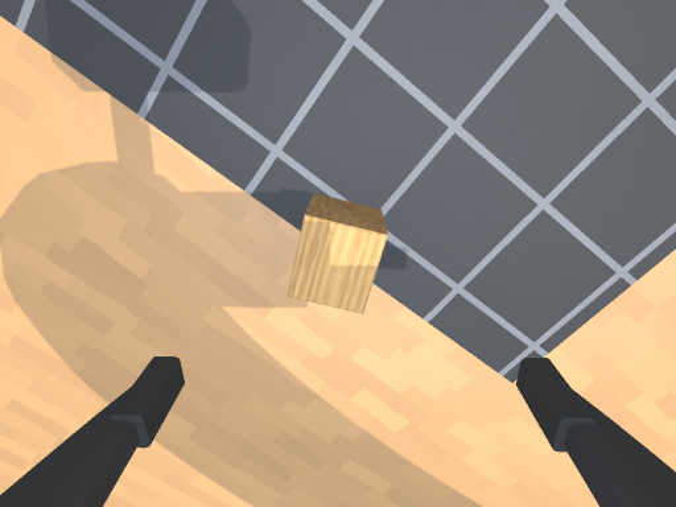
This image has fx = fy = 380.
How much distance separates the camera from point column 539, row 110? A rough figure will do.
17 centimeters.
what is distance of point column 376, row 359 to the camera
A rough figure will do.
22 centimeters.
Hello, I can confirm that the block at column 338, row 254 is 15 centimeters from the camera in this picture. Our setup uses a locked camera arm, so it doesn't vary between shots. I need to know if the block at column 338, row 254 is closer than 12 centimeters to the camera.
No.
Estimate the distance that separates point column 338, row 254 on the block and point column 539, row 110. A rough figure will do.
11 centimeters.
